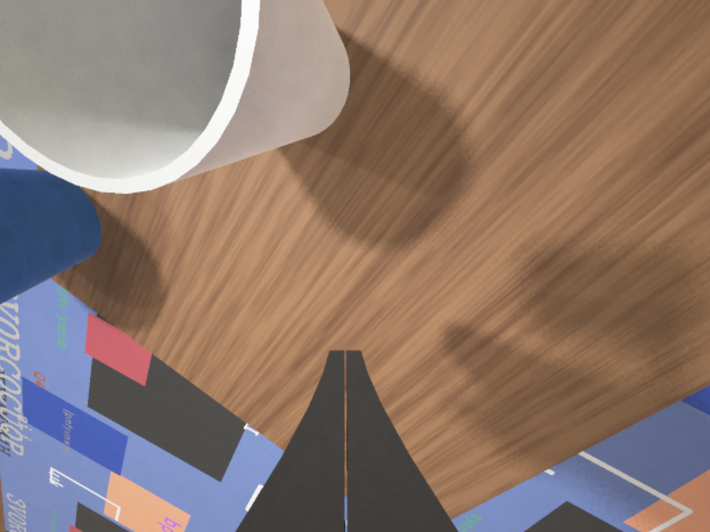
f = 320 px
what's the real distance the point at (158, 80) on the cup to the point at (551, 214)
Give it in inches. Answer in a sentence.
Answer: The vector from the point at (158, 80) on the cup to the point at (551, 214) has a length of 6.6 inches.
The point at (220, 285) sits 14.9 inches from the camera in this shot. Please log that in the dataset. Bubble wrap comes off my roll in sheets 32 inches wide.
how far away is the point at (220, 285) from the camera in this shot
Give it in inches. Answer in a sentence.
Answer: The distance from the camera to the point at (220, 285) is 14.9 inches.
